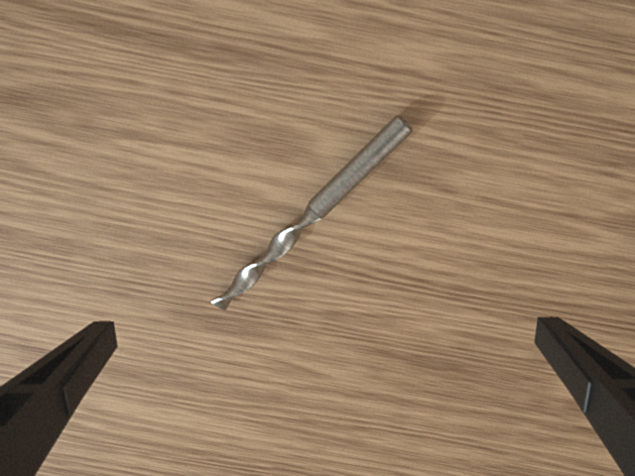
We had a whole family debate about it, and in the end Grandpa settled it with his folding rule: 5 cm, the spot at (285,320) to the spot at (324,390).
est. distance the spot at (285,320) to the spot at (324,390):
5 cm
